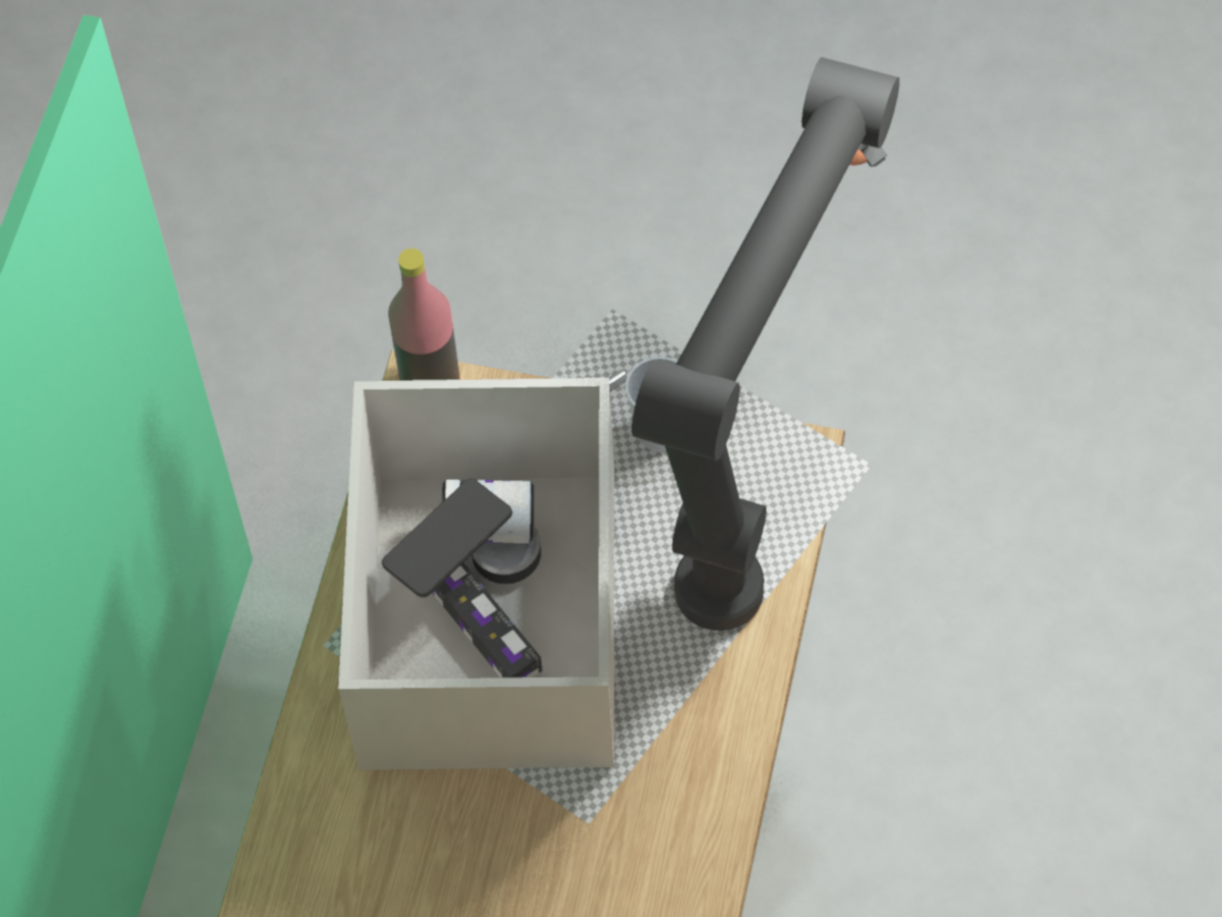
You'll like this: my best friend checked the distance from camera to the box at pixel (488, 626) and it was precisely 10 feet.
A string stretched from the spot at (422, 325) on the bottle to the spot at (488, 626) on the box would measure 1 foot.
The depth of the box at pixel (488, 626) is 10 feet.
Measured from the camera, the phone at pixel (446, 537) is 10 feet away.
